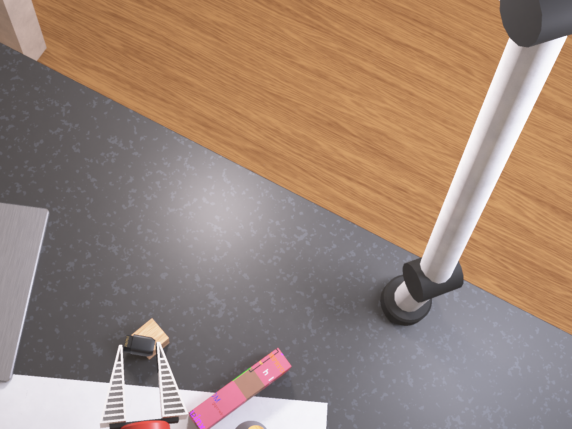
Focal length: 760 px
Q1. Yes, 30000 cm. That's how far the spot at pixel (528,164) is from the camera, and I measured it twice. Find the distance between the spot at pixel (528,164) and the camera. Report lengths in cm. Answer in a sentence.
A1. Roughly 246.9 cm. The 30000 cm figure must have the wrong number or unit.

